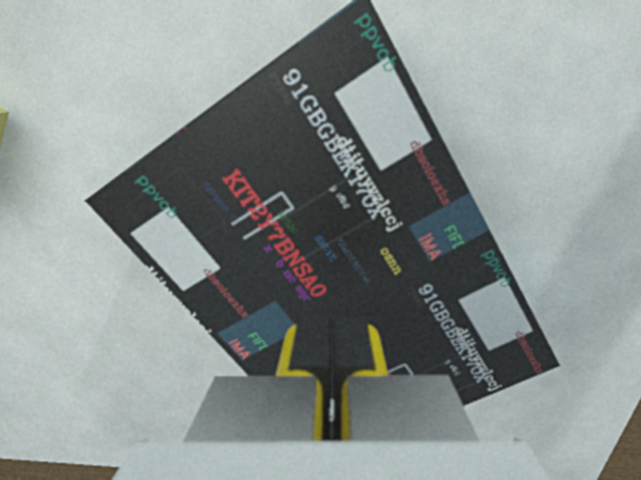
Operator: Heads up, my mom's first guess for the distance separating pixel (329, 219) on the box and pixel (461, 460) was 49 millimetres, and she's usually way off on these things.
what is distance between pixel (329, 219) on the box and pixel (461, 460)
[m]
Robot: My estimate is 0.098 metres.
